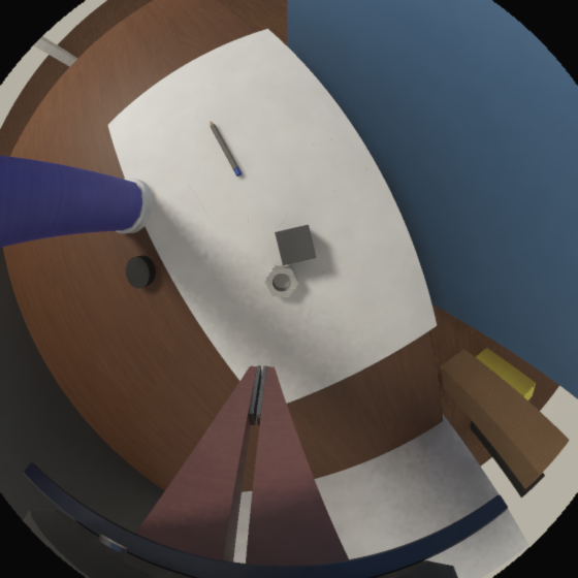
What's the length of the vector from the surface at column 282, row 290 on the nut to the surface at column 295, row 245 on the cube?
roughly 69 millimeters
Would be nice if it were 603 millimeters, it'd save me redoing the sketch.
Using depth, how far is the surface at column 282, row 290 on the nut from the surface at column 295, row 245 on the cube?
roughly 69 millimeters
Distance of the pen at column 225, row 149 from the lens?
roughly 252 millimeters
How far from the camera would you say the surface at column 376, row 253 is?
roughly 297 millimeters
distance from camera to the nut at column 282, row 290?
roughly 295 millimeters
